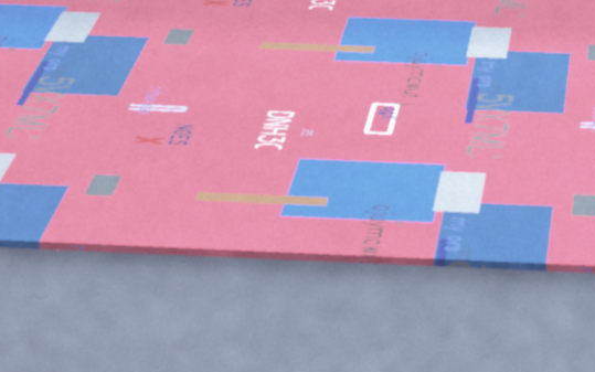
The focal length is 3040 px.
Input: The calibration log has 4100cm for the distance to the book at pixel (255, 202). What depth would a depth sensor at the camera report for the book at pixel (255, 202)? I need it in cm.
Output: Roughly 39.5cm. The 4100cm figure must have the wrong number or unit.
